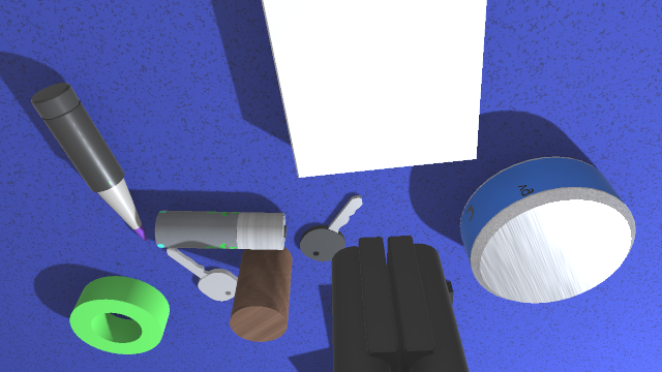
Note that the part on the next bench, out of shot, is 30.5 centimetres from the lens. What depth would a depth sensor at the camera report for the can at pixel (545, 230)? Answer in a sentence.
The camera sees the can at pixel (545, 230) at a depth of 25 centimetres.
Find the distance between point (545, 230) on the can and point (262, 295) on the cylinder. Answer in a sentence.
A string stretched from point (545, 230) on the can to point (262, 295) on the cylinder would measure 15.1 centimetres.
